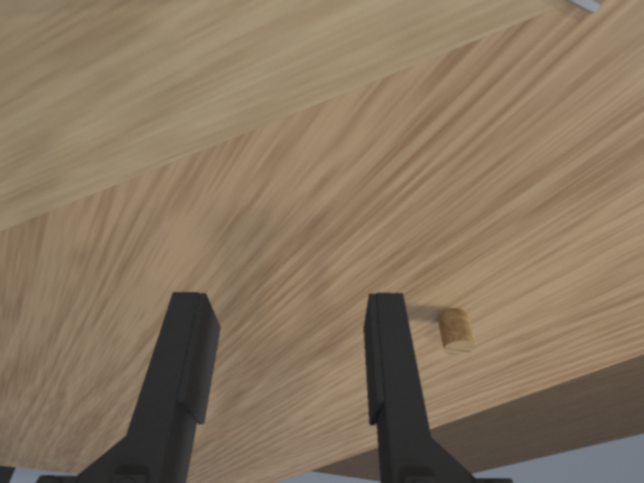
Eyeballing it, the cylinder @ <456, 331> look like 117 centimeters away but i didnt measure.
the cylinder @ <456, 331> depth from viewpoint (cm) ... 29
